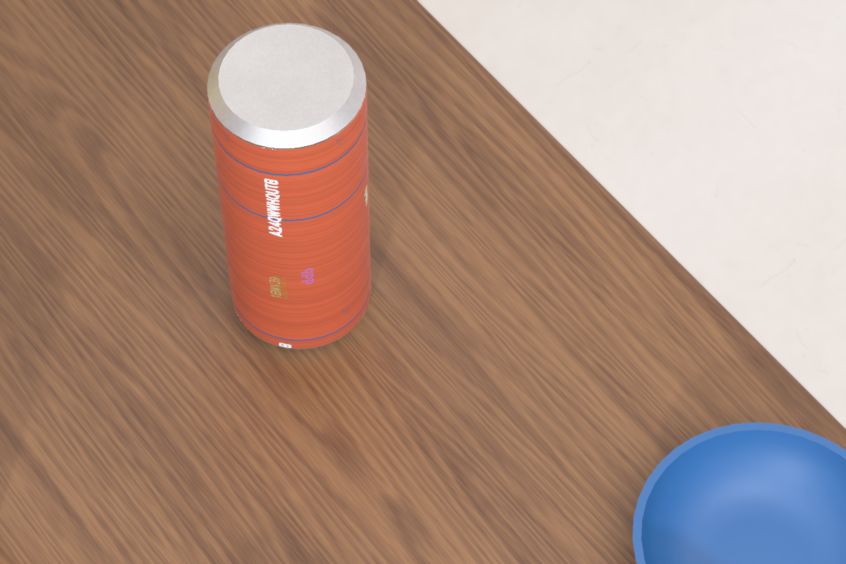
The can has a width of 2 in.
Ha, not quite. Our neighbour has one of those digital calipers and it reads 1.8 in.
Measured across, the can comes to 1.8 in.
